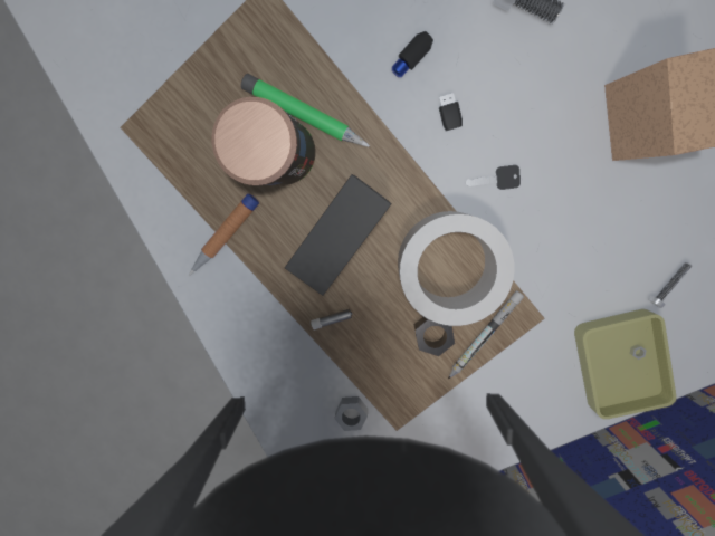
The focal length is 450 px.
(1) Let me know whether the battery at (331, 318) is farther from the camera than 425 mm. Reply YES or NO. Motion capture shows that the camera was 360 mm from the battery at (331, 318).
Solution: NO
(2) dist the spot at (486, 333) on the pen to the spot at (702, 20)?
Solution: 269 mm
